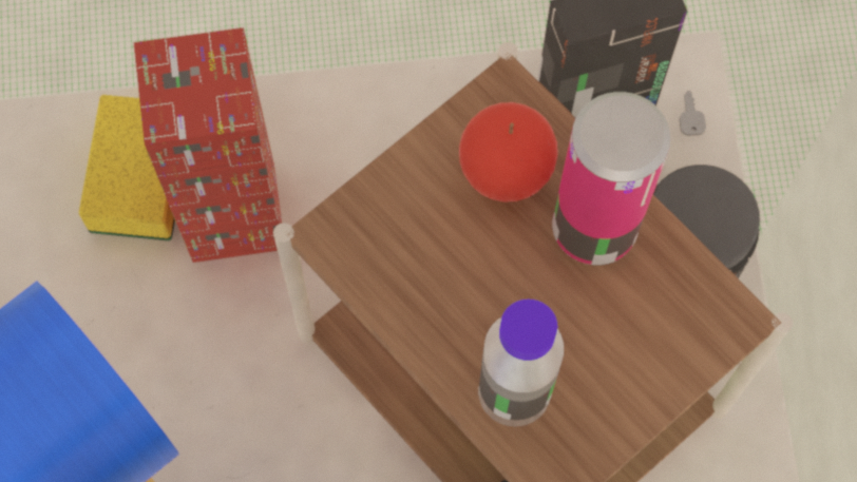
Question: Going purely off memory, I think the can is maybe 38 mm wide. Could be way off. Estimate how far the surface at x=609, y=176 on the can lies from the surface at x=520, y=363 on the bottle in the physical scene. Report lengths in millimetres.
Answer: ~111 mm.

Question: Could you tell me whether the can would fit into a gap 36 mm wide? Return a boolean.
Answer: False

